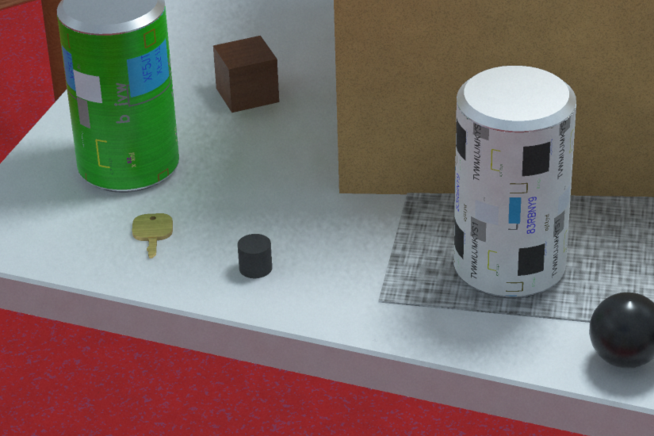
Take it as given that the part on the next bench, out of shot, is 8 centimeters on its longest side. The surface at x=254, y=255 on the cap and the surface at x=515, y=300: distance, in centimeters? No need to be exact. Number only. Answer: 15
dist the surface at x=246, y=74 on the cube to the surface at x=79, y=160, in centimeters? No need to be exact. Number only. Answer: 13
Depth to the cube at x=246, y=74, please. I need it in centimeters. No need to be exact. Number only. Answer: 121
